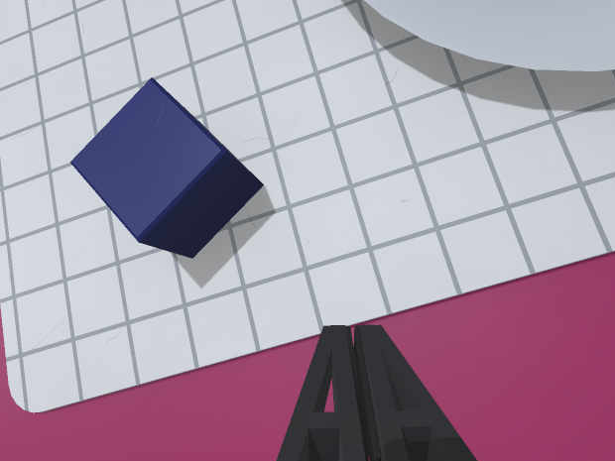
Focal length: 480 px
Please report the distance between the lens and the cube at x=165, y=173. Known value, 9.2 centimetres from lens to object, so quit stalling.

9.2 centimetres

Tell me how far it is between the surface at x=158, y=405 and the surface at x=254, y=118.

About 7.1 centimetres

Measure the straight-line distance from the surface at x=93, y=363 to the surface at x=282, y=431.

About 4.8 centimetres

